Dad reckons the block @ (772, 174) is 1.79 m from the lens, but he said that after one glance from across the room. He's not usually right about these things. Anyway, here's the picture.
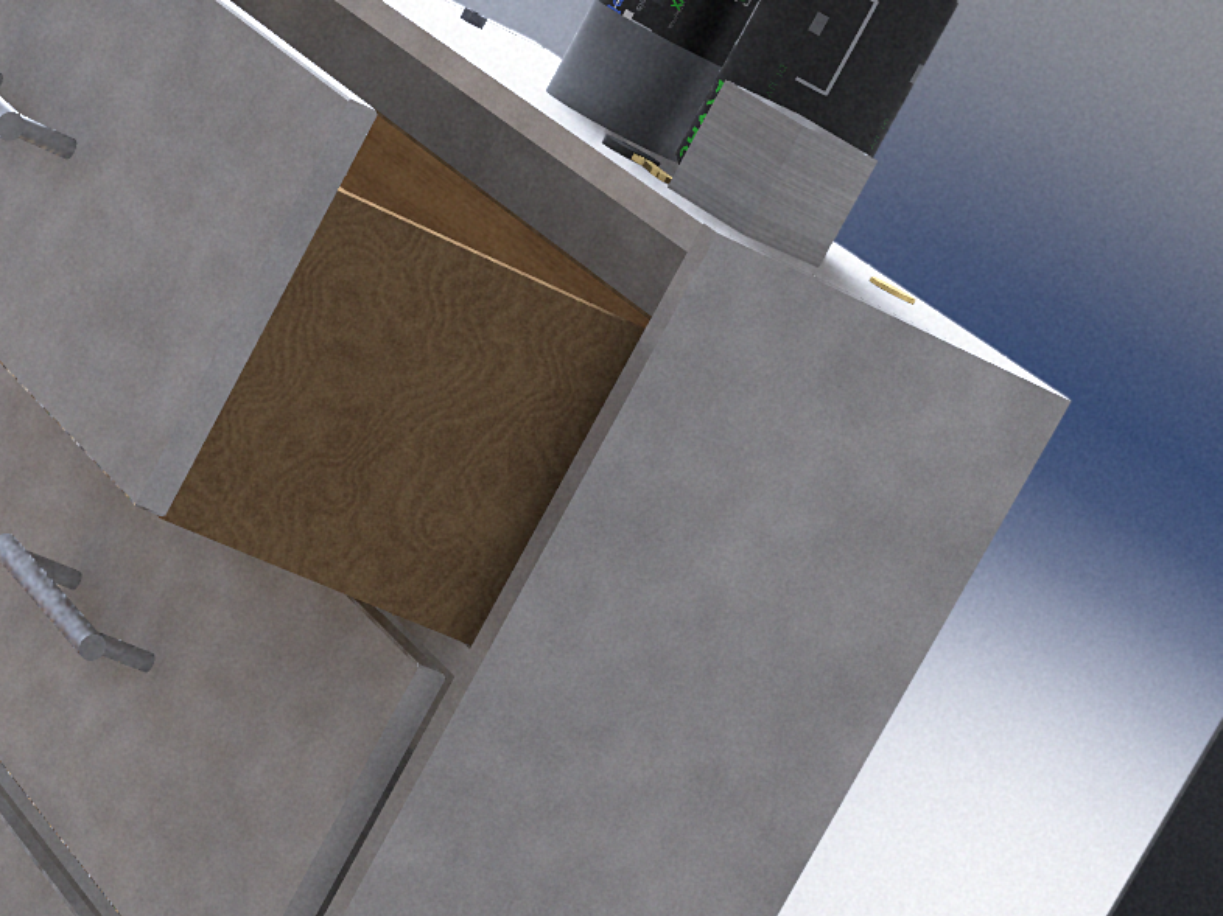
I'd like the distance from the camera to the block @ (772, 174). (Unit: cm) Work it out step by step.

Physical size ≈ 5.9 cm
Edge pixels: (697, 133), (845, 216)
Size in the image = √((845 − 697)² + (216 − 133)²) = 170 px
Focal length ≈ 4740 px
Depth = focal length × physical size / size in the image = 4740 × 5.9 / 170 = 164.5 cm
